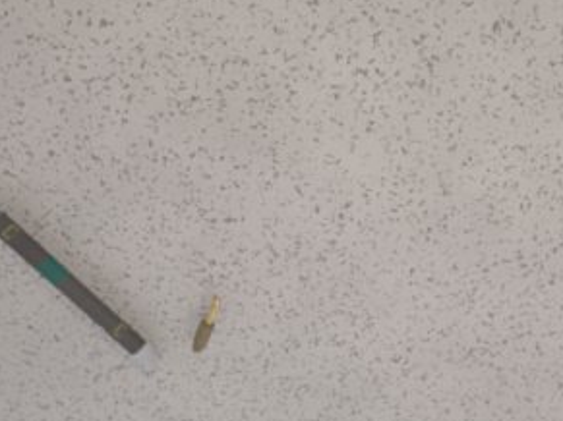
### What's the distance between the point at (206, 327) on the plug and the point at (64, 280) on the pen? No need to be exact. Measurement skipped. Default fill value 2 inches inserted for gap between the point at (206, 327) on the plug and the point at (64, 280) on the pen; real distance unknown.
3 inches.

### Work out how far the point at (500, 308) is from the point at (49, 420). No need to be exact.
11 inches.

